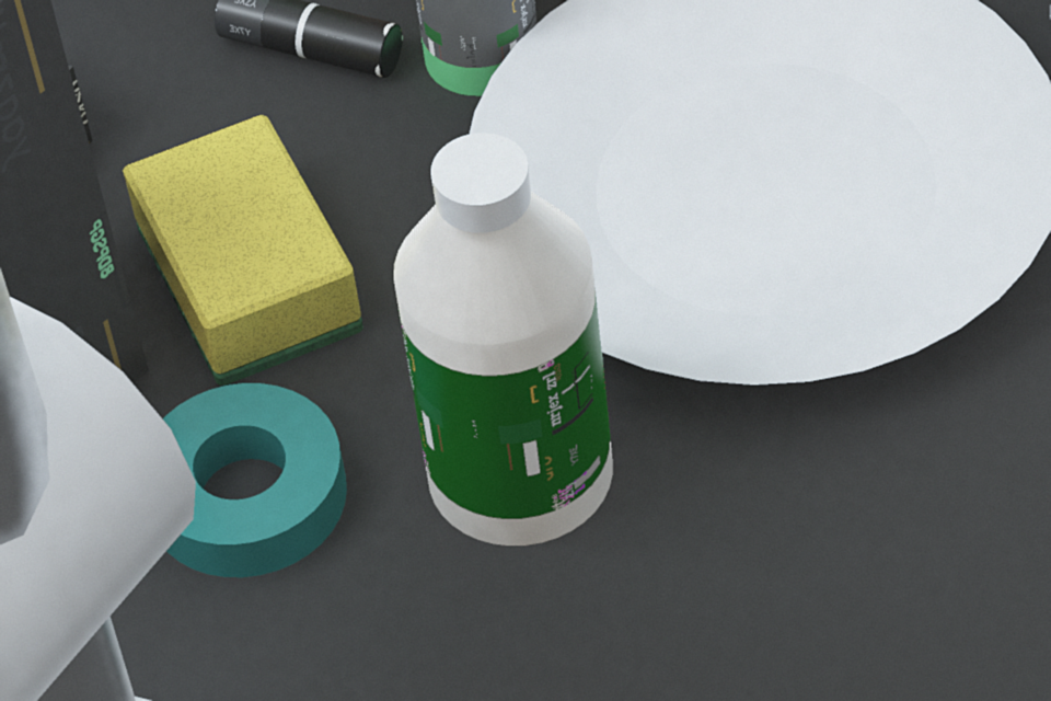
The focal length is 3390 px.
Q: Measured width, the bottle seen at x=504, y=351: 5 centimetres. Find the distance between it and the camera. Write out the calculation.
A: True size = 5.0 cm (given)
Edge pixels: (406, 354), (598, 323)
Apparent size = √((598 - 406)² + (354 - 323)²) = 194 px
Depth = focal length × true size / apparent size = 3390 × 5.0 / 194 = 87.4 cm
